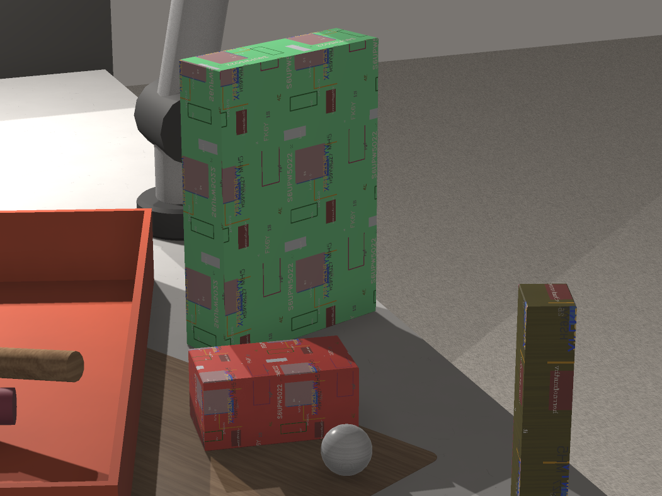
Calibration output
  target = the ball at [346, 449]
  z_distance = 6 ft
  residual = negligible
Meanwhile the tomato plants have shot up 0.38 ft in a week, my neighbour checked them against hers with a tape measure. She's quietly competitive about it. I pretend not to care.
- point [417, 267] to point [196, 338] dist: 12 ft
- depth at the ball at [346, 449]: 6 ft
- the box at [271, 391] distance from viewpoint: 6 ft
